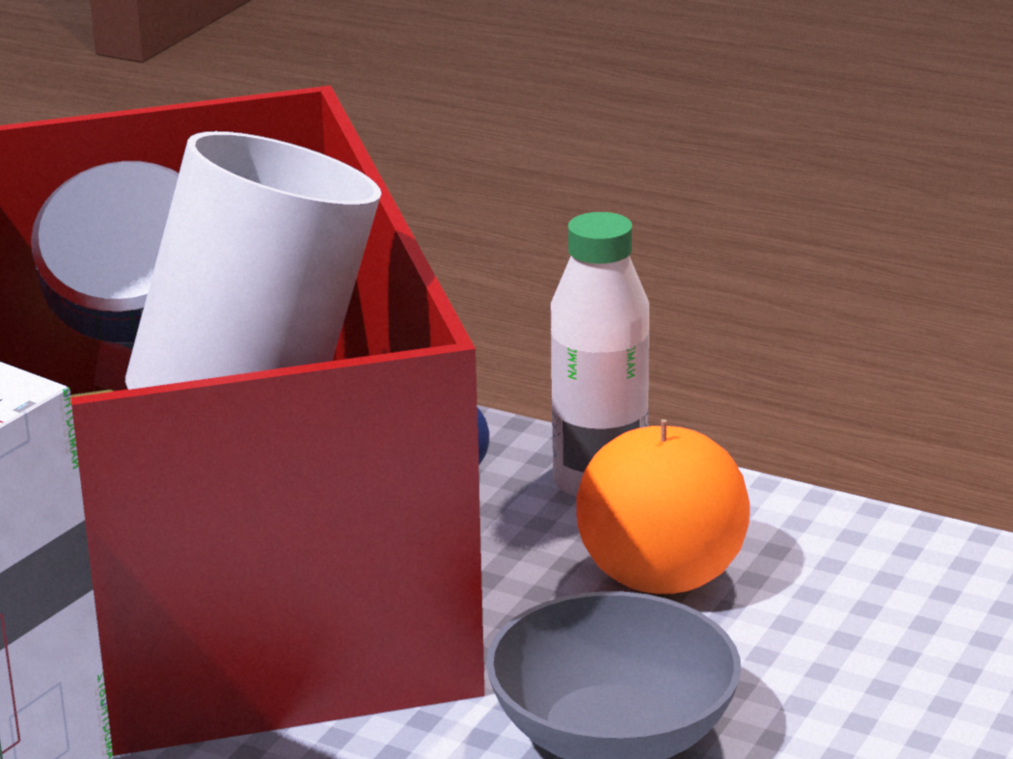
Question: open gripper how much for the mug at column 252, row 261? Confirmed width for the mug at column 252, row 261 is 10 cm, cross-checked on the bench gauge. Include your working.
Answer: Physical span = 10.0 cm (from the question)
Answer: 10.0 cm
